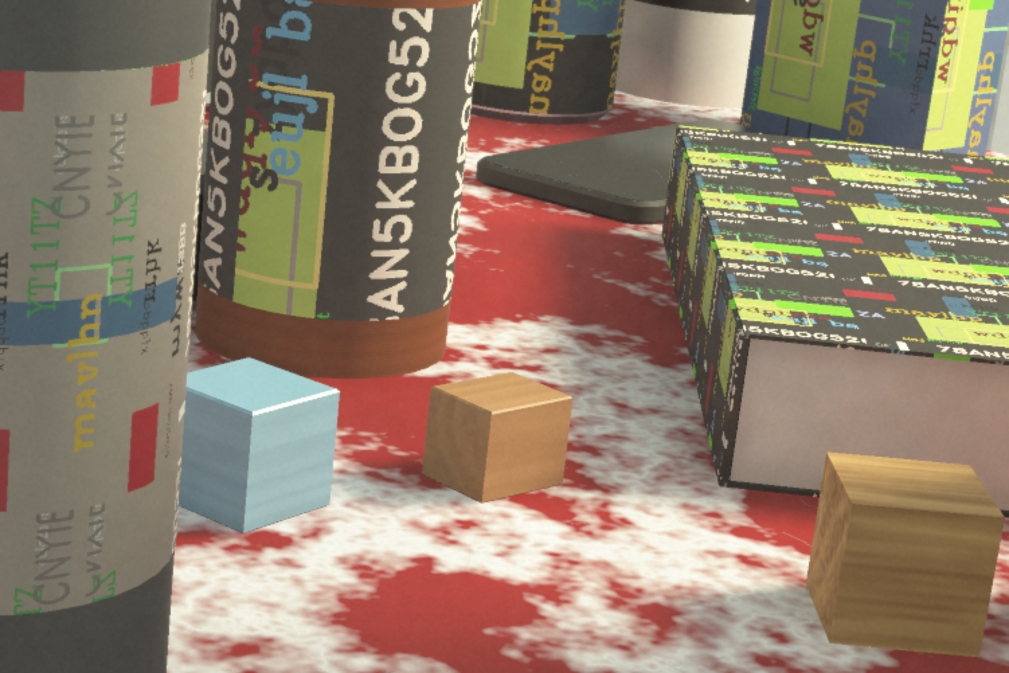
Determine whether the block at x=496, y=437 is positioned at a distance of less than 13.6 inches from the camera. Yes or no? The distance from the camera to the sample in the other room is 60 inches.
No.
